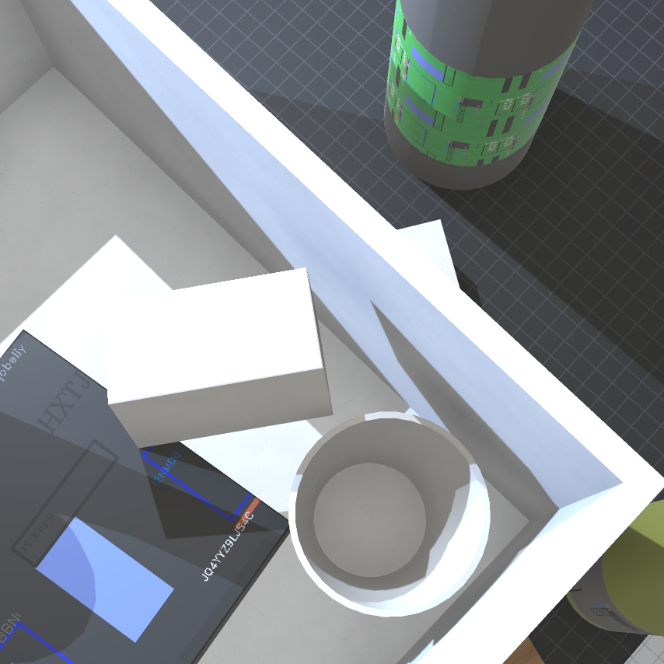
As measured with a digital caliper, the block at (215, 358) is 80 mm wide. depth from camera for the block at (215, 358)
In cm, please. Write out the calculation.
Real size = 8.0 cm (from the question)
Edge pixels: (107, 377), (320, 341)
Size in the image = √((320 - 107)² + (377 - 341)²) = 216 px
Focal length ≈ 1240 px
Distance = focal length × real size / size in the image = 1240 × 8.0 / 216 = 45.9 cm
